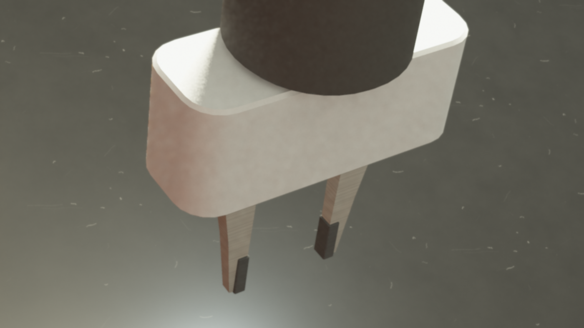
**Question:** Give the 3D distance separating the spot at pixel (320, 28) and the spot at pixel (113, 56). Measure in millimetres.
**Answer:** Roughly 1401 millimetres in a straight line.

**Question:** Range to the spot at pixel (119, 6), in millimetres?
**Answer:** I'd say 1912 millimetres.

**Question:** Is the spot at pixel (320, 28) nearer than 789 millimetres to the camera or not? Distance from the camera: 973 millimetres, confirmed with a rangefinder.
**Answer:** No.

